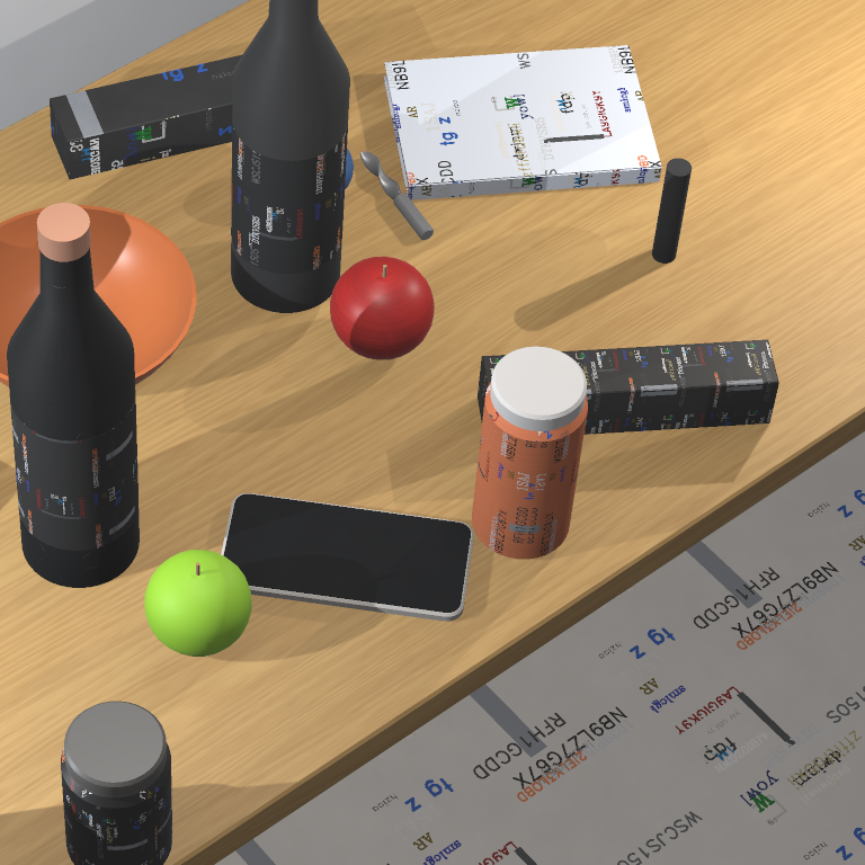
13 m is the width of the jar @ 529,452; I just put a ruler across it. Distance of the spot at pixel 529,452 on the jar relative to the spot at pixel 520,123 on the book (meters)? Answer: It's about 0.39 m.
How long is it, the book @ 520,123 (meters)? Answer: I make the book @ 520,123 about 0.18 m.
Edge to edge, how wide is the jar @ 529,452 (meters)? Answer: 13 m can't be right. It looks like about 0.06 m.
